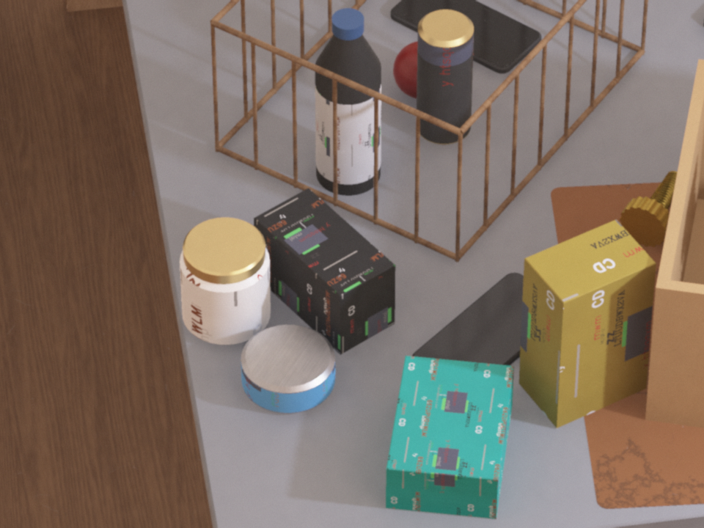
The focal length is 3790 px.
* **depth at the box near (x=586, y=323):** 3.32 meters
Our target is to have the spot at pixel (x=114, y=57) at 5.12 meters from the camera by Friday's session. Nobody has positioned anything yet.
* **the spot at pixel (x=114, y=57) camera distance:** 4.91 meters
